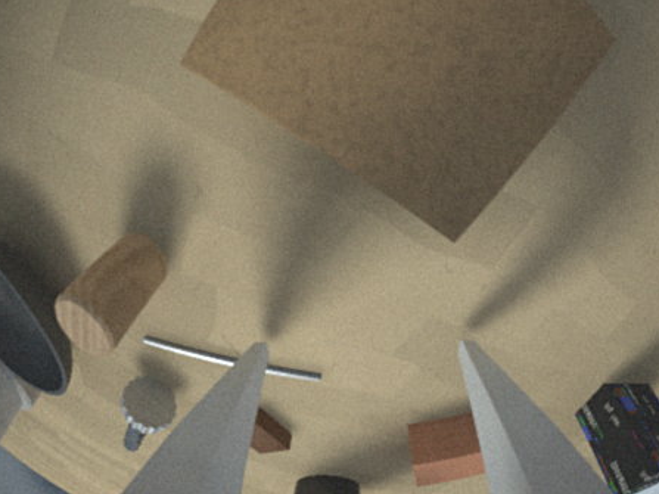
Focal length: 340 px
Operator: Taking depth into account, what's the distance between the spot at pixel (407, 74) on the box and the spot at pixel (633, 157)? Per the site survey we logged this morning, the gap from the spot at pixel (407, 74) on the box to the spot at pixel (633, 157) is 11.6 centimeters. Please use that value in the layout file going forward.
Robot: 11.6 centimeters
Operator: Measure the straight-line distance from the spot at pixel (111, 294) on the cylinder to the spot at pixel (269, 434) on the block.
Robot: 12.4 centimeters
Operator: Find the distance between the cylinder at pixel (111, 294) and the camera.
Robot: 9.7 centimeters
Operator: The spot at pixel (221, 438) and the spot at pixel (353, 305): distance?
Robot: 7.4 centimeters
